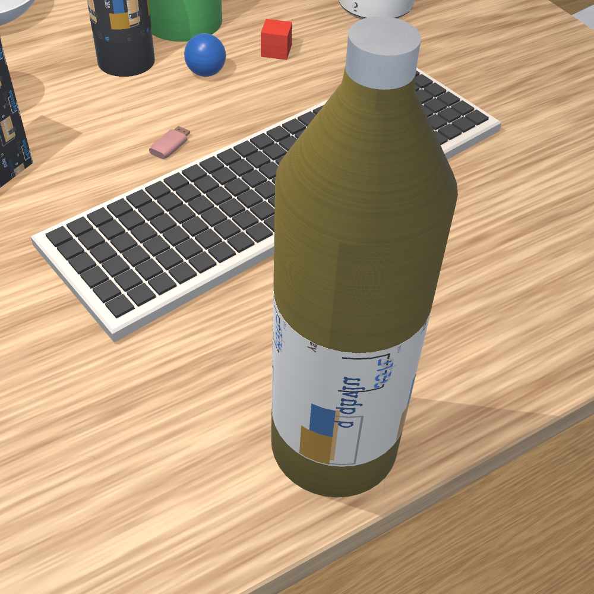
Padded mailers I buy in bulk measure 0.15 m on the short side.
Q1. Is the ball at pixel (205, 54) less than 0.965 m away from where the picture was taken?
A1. yep

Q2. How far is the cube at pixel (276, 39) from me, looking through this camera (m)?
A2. 0.866 m

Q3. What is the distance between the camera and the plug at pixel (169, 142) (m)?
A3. 0.768 m

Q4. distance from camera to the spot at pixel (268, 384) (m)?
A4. 0.599 m

